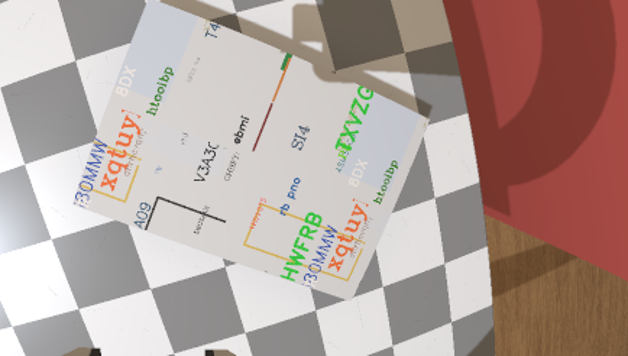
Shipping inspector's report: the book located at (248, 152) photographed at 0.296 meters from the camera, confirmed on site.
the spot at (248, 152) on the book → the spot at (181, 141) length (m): 0.039
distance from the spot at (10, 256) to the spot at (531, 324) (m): 1.253
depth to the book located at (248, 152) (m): 0.296
